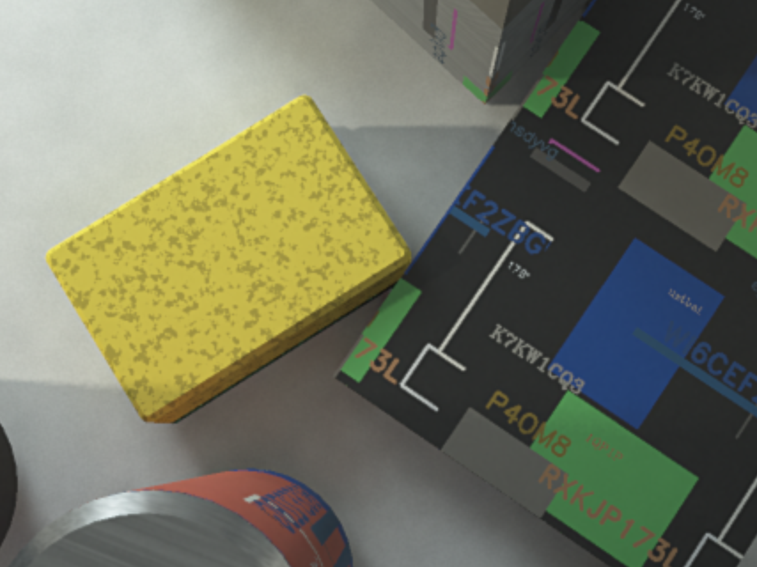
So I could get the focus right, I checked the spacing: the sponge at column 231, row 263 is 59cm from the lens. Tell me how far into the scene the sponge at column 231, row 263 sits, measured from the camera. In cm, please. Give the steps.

Distance from the camera ≈ 59.0 cm, as given
No estimate is needed, so the answer is 59.0 cm.
